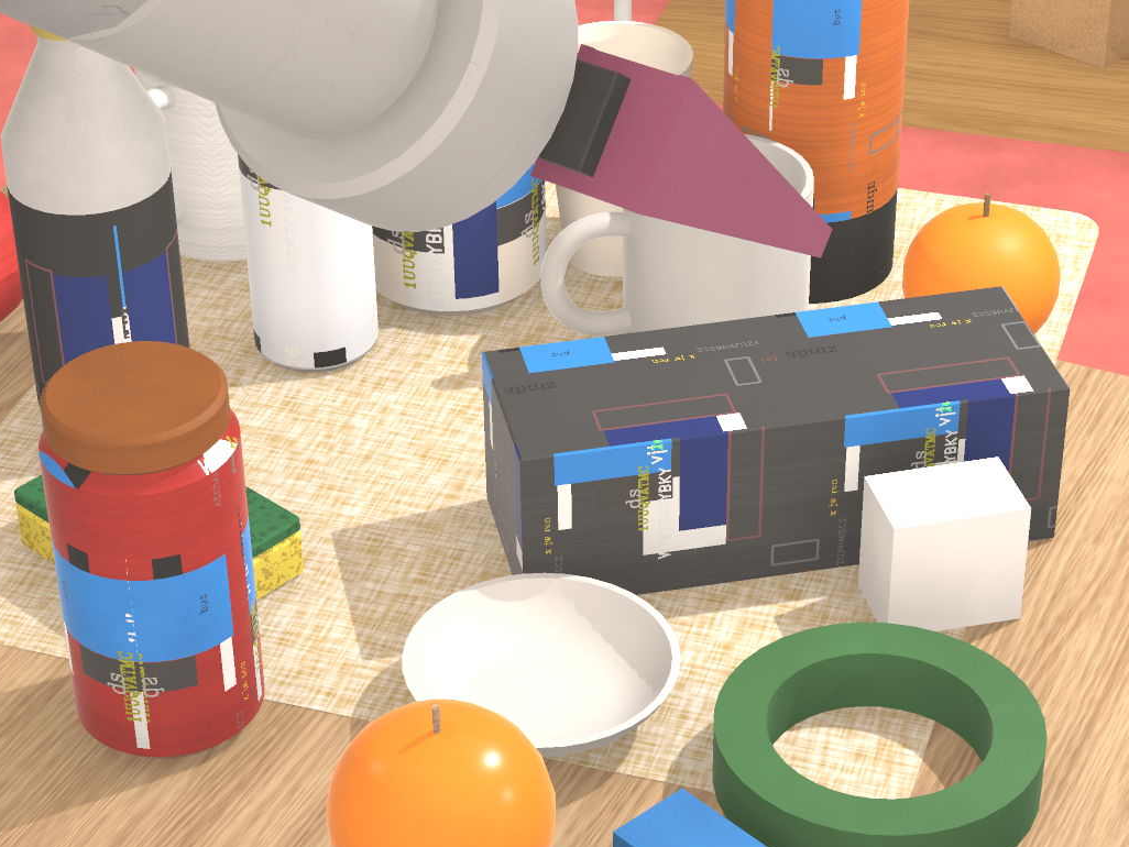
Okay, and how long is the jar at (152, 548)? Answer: 146 millimetres
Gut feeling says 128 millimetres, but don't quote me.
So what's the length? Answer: 146 millimetres
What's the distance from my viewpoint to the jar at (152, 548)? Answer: 928 millimetres
